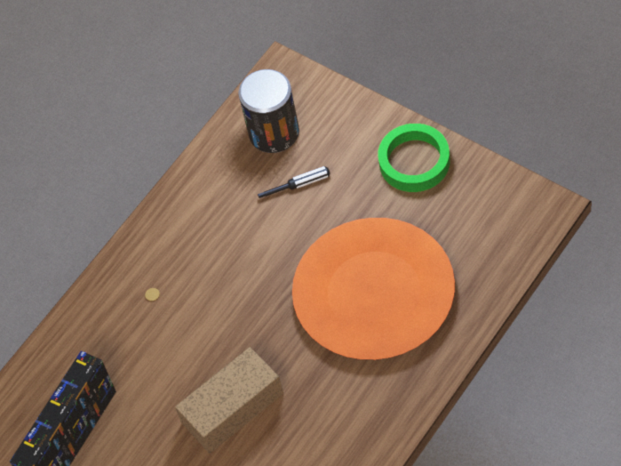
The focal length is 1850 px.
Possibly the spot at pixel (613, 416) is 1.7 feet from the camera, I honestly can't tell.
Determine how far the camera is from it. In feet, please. 11.3
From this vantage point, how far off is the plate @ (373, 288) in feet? 8.3
